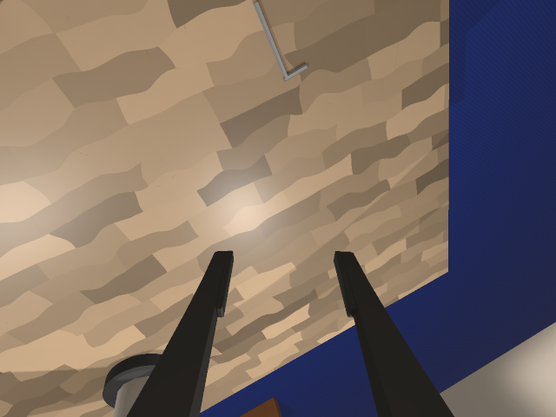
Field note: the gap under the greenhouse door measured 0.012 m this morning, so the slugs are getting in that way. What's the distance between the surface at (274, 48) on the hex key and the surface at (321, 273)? 0.288 m
